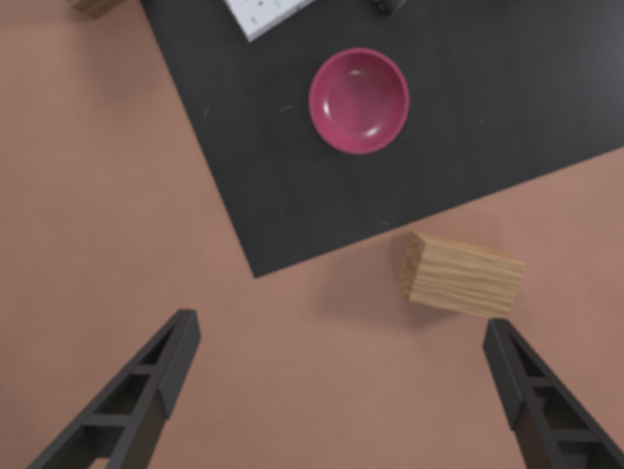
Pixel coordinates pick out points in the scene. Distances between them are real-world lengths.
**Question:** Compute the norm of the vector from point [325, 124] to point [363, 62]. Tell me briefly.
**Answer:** Approximately 0.059 m.

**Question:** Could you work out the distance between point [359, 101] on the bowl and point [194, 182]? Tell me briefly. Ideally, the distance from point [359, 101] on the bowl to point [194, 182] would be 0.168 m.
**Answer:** ~0.158 m

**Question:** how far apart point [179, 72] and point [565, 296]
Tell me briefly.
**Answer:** Roughly 0.422 m in a straight line.

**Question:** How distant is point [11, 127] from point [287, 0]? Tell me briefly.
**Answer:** About 0.243 m apart.

